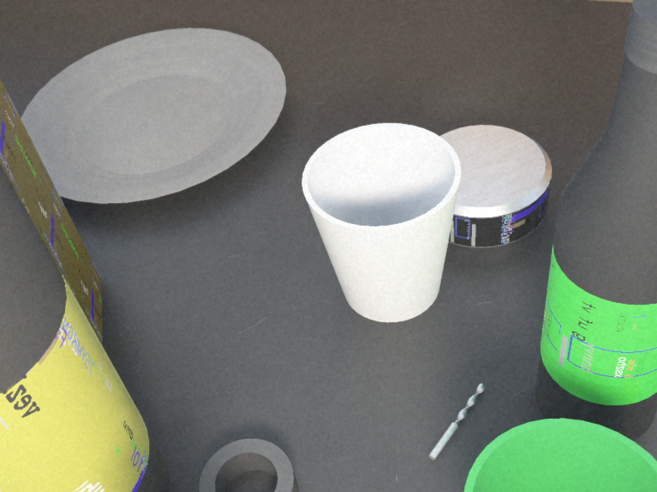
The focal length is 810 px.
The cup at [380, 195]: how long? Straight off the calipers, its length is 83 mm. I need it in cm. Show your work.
Real span = 8.3 cm, as given
So the length is 8.3 cm.
